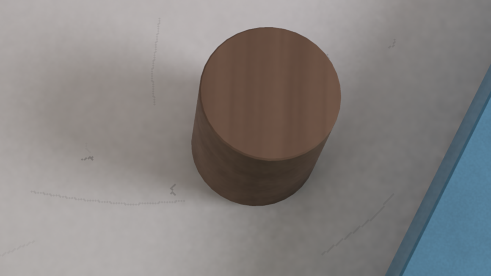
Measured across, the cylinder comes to 0.04 metres.
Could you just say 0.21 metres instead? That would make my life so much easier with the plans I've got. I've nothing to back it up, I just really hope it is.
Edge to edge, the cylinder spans 0.04 metres.
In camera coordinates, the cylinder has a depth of 0.37 metres.
